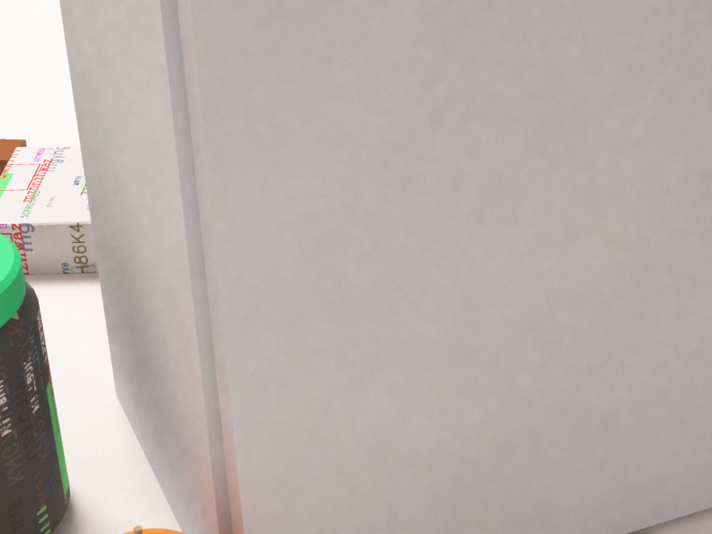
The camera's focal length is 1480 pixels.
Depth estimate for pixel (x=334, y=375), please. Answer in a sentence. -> The depth is 444 millimetres.
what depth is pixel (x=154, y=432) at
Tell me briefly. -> About 549 millimetres.
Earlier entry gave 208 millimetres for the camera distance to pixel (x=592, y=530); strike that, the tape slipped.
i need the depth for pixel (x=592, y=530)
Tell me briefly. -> About 514 millimetres from the camera.
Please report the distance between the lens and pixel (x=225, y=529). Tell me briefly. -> 472 millimetres or so.
